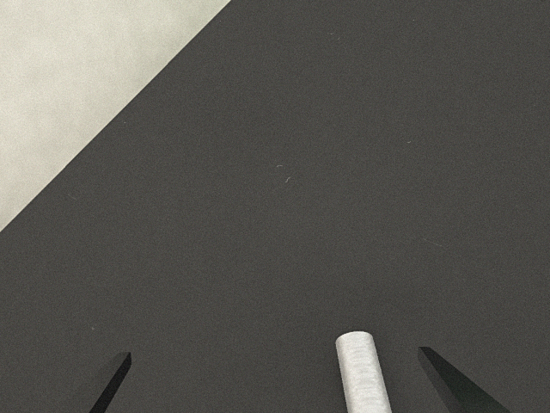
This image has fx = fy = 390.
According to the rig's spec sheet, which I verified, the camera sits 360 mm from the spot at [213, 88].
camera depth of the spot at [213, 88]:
360 mm
